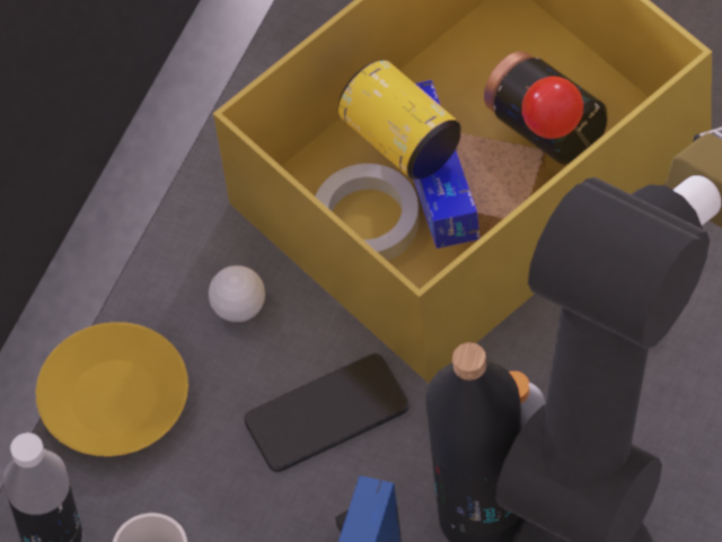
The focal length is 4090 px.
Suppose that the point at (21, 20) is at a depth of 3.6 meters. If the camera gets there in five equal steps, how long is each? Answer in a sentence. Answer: It works out to 0.72 meters.
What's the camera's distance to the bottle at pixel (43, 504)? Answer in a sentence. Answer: The range from the camera to the bottle at pixel (43, 504) is 3.03 meters.
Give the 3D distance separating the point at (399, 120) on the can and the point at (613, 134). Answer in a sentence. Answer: Measured point to point, the point at (399, 120) on the can and the point at (613, 134) are 0.17 meters apart.
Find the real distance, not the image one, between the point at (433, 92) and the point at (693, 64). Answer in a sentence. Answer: Between the point at (433, 92) and the point at (693, 64), the distance is 0.23 meters.
